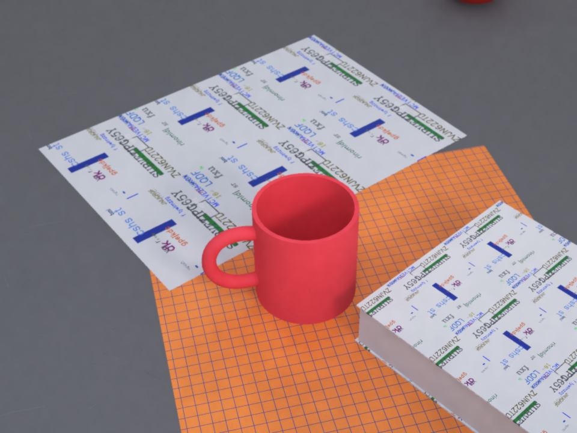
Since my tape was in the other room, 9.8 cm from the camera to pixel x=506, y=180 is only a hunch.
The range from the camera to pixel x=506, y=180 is 75.7 cm.
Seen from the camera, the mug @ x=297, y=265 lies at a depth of 60.8 cm.
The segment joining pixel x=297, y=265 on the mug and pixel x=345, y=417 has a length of 10.1 cm.
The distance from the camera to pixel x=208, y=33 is 93.4 cm.
